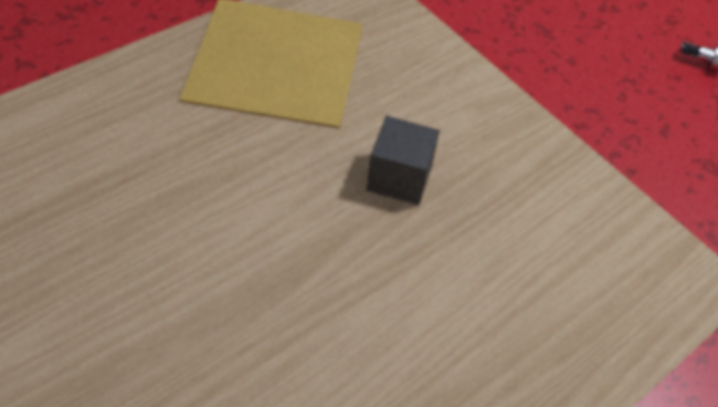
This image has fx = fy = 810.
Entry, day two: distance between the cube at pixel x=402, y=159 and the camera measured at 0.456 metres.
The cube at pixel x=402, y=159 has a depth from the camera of 0.456 metres.
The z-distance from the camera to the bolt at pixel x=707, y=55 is 0.567 metres.
